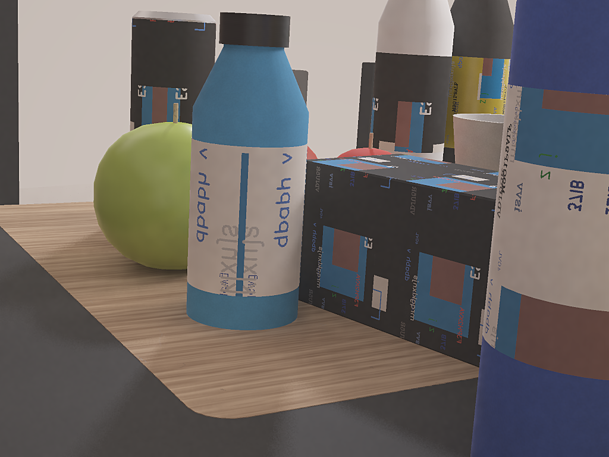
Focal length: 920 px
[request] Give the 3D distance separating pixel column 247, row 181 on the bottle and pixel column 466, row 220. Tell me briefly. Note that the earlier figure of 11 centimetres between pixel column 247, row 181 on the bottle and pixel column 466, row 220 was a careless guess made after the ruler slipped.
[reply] Pixel column 247, row 181 on the bottle and pixel column 466, row 220 are 9.1 centimetres apart.
